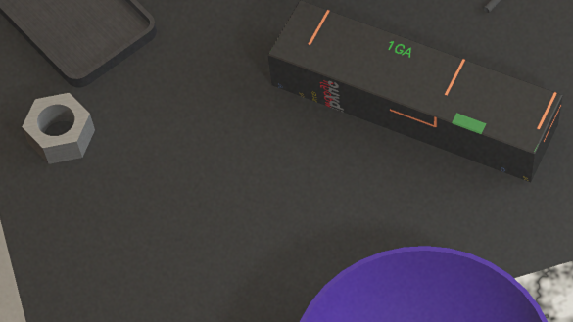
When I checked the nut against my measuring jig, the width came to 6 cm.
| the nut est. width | 6 cm |
